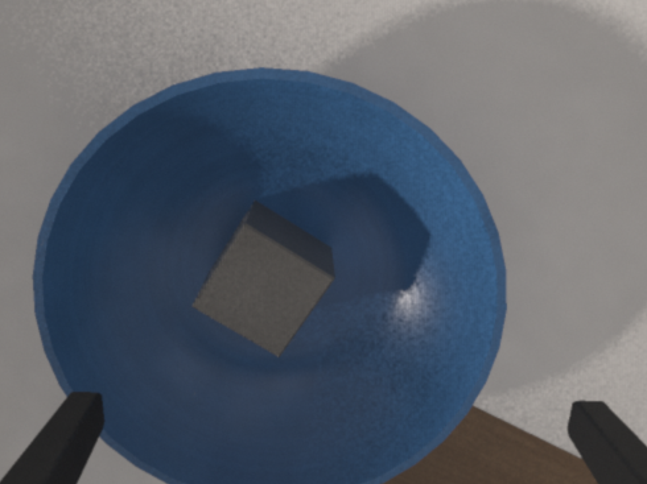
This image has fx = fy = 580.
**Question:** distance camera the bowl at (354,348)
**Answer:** 224mm

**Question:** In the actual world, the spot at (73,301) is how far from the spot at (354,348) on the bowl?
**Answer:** 103mm

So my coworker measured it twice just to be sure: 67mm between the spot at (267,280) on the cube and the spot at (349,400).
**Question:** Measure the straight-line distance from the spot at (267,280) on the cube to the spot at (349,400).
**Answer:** 67mm

